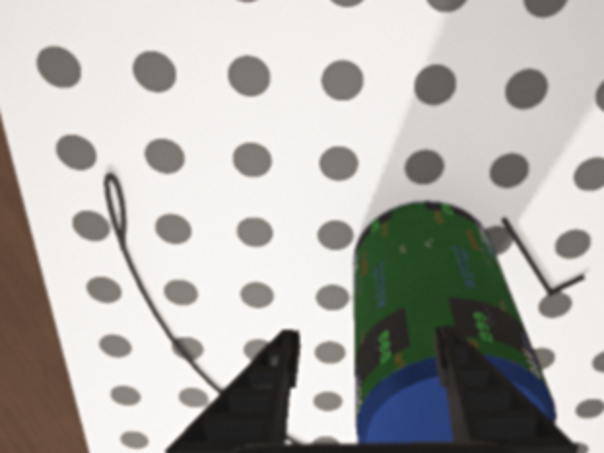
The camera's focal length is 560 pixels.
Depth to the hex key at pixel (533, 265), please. 29.3 centimeters
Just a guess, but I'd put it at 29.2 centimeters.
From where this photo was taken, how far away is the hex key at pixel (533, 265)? 29.3 centimeters
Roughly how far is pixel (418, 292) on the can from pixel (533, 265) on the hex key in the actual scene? 10.6 centimeters
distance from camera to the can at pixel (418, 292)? 22 centimeters
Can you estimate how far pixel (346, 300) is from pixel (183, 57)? 15.5 centimeters
